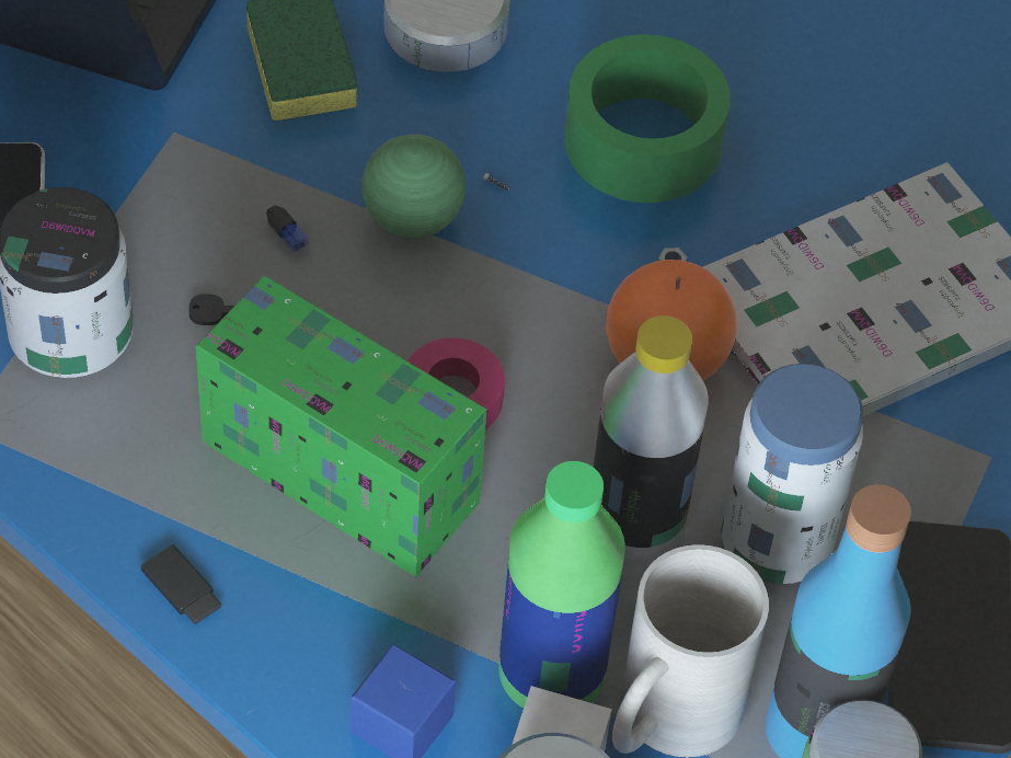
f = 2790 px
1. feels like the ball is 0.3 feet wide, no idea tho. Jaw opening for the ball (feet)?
about 0.2 feet
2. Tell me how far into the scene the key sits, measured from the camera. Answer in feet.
about 5.8 feet
